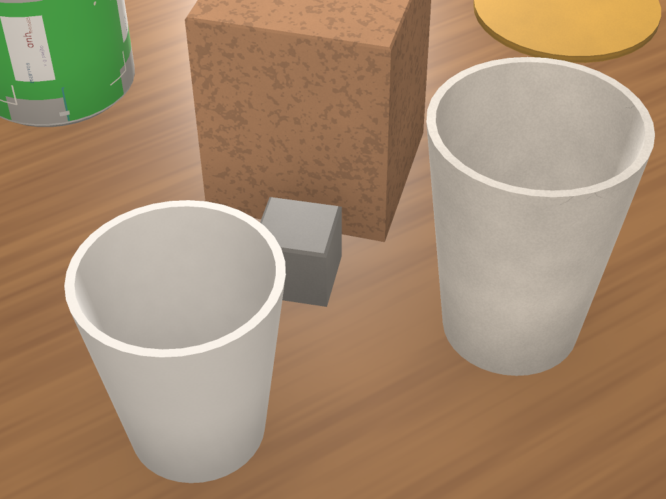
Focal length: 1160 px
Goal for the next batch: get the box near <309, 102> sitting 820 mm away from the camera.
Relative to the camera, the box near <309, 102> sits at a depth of 434 mm.
